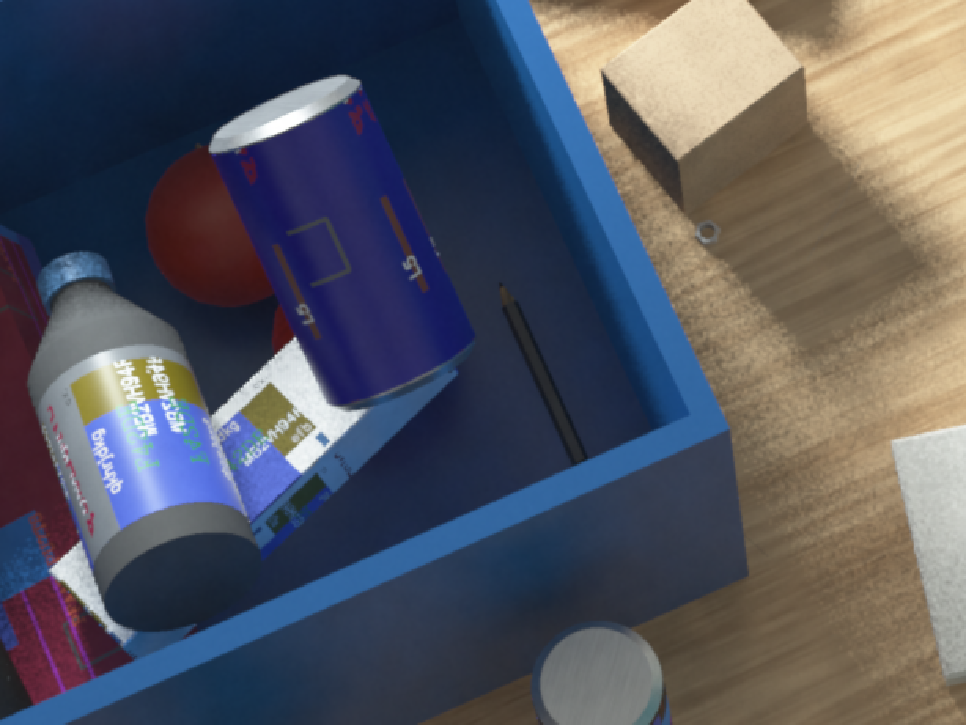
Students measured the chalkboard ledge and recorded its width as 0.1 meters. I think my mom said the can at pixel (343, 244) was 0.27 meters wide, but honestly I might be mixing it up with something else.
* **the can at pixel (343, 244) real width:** 0.06 meters
